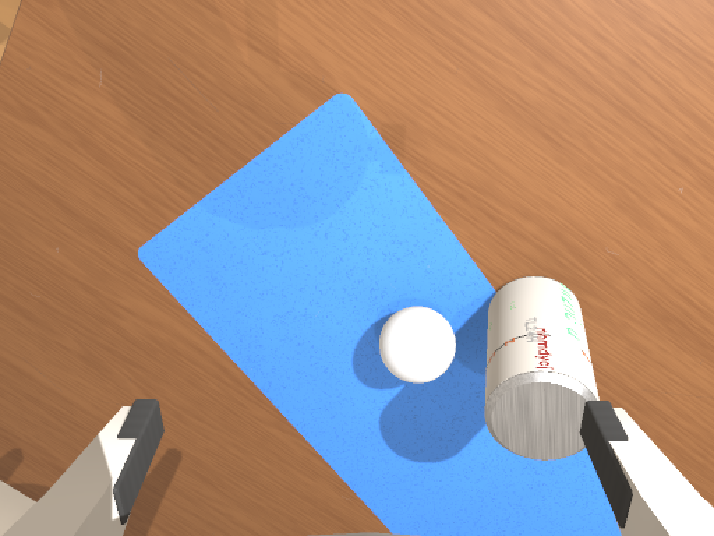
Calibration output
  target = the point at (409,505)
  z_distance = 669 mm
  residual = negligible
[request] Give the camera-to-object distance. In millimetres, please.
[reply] 669 mm
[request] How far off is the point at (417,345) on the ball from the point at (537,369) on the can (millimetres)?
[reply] 118 mm
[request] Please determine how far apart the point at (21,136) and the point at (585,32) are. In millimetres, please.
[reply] 465 mm
